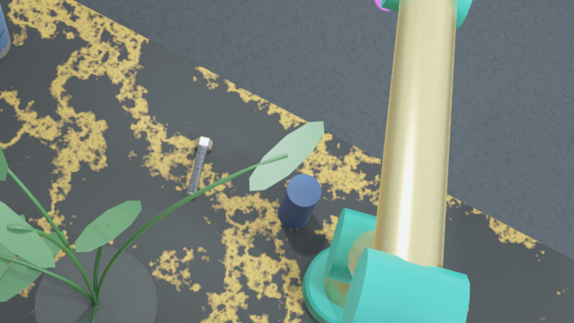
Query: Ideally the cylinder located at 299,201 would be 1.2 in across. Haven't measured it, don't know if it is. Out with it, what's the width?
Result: 1.5 in
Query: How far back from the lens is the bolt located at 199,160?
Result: 47.7 in
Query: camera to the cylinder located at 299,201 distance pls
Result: 44.4 in
